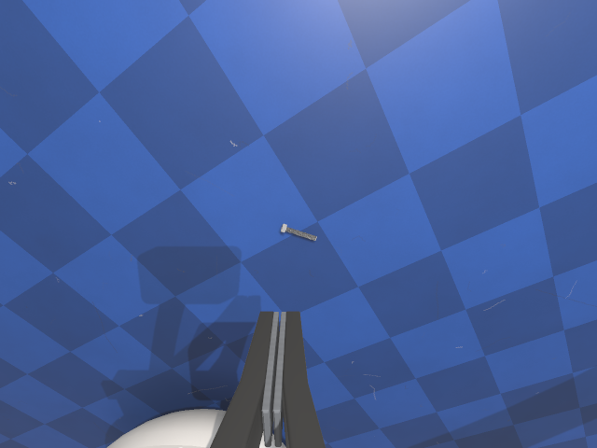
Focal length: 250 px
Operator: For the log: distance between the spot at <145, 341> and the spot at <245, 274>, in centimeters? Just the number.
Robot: 10.2
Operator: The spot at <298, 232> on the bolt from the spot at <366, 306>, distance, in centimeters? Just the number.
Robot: 7.5
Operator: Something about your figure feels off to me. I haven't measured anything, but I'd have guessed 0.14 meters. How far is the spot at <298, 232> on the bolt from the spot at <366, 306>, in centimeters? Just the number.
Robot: 7.5
